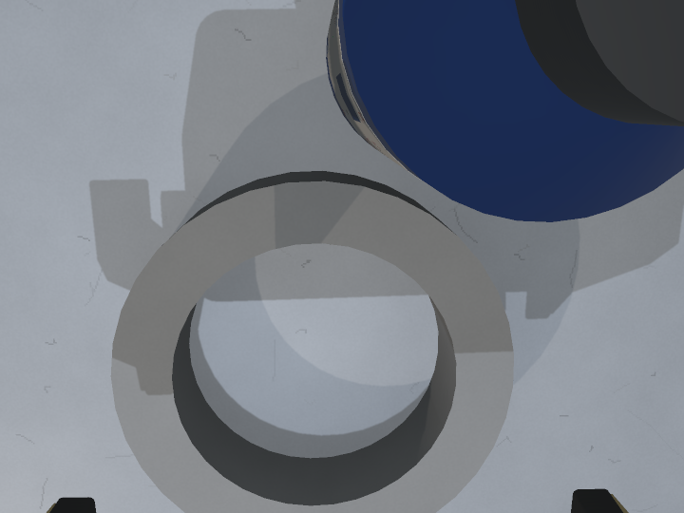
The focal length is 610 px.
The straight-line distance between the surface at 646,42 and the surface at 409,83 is 3.3 cm.
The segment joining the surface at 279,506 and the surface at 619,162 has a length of 13.8 cm.
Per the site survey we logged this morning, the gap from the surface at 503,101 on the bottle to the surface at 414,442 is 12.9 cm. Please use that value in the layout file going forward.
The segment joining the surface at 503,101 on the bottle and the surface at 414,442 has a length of 12.9 cm.
